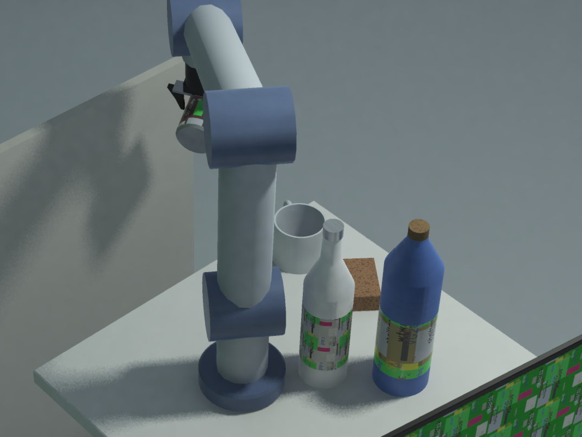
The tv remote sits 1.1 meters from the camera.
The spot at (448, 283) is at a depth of 3.7 meters.
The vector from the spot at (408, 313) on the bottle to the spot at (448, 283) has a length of 1.5 meters.
